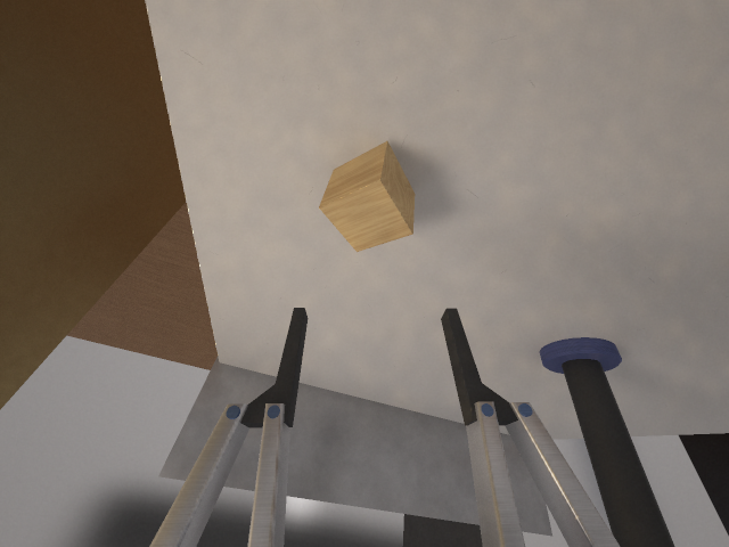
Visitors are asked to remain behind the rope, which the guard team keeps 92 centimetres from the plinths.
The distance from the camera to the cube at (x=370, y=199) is 16.5 centimetres.
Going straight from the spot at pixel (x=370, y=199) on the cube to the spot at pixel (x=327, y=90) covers 7.3 centimetres.
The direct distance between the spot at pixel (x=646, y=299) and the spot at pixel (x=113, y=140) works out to 95.7 centimetres.
